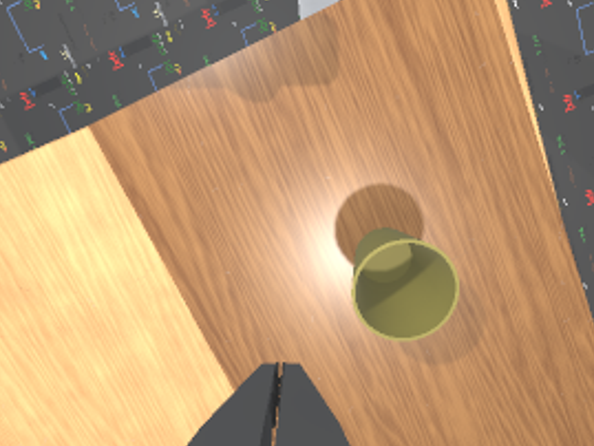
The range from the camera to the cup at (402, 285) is 45.7 centimeters.
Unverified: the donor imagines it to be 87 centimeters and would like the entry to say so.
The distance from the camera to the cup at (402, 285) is 45.7 centimeters.
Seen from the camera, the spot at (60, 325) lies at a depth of 50.2 centimeters.
